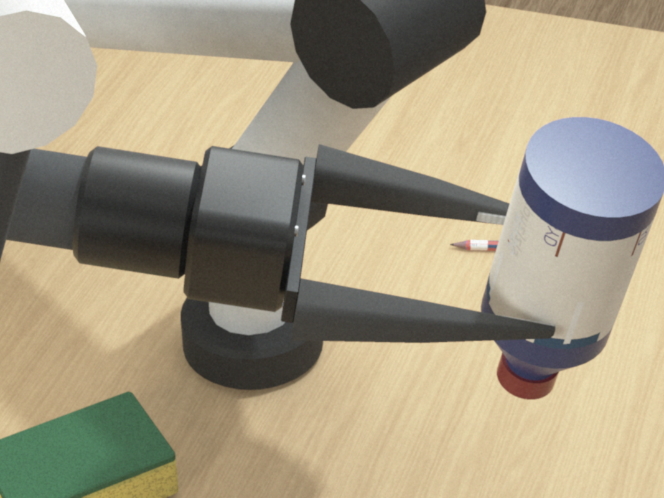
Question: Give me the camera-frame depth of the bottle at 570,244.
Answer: about 77.8 cm

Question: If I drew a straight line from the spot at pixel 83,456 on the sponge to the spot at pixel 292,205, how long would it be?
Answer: about 34.4 cm

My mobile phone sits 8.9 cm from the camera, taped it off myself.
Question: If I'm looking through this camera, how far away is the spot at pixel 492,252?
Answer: about 130.3 cm

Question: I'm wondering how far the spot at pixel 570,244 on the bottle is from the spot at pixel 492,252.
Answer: about 52.5 cm

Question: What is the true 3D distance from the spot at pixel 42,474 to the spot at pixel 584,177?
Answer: about 44.7 cm

